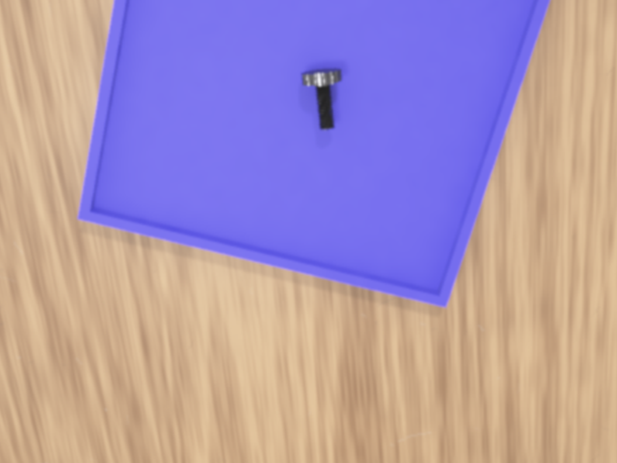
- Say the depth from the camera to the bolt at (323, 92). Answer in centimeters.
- 40.1 centimetres.
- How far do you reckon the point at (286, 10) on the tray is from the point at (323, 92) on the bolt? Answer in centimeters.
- About 4.2 centimetres.
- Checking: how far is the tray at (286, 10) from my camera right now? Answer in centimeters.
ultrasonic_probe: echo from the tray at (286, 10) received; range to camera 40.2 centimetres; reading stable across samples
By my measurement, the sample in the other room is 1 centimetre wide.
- 40.2 centimetres.
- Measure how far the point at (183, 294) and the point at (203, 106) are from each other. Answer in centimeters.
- It comes to 10.2 centimetres.
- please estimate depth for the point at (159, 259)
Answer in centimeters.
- The camera is 44.3 centimetres from the point at (159, 259).
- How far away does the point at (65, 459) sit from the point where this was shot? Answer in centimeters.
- The depth is 48 centimetres.
